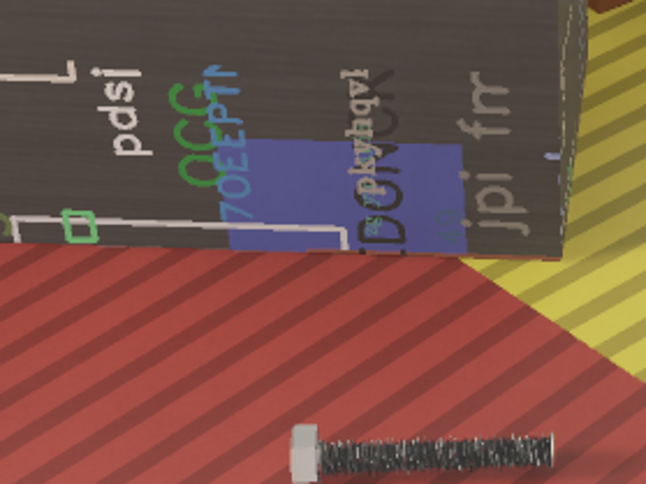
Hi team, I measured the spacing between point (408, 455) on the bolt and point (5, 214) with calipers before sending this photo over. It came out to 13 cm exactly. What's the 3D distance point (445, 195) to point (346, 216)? 2.4 cm
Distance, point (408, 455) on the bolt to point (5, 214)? 13 cm
